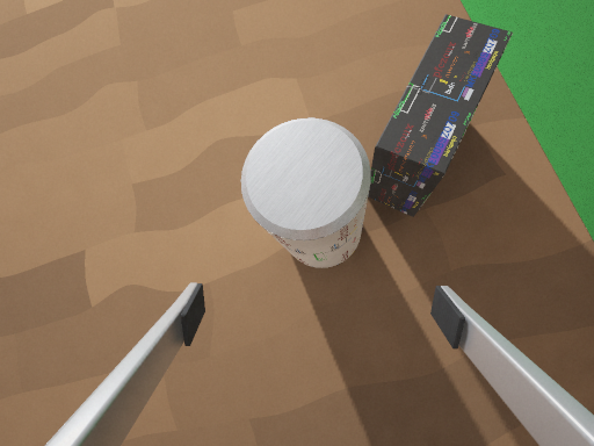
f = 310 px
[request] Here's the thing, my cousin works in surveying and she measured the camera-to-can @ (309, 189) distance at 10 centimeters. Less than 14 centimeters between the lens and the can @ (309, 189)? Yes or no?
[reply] Yes.
